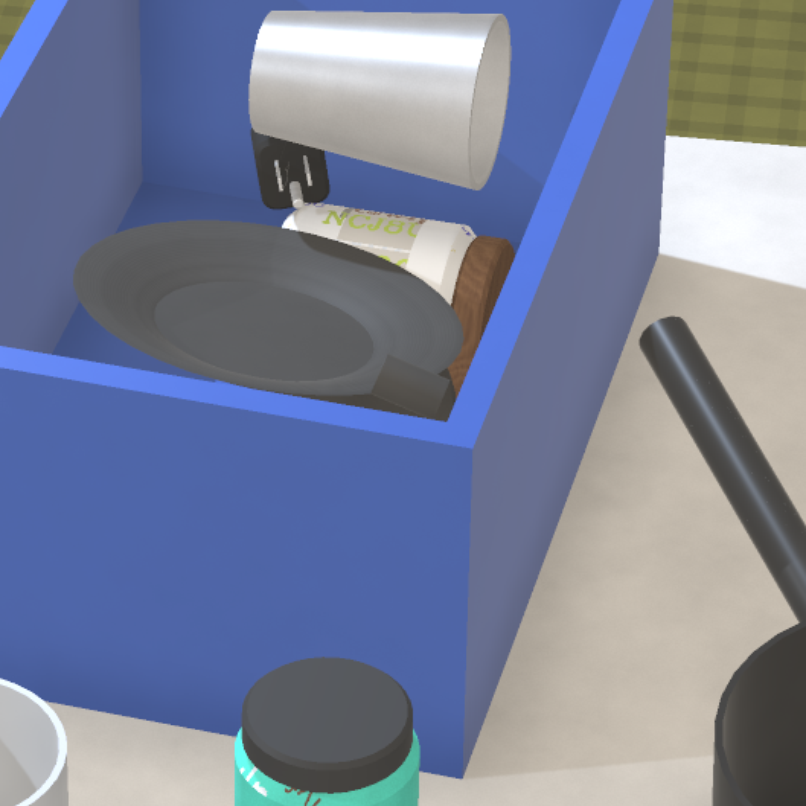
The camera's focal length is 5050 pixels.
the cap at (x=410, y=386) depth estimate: 2.05 m
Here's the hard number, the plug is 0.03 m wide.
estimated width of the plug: 0.03 m
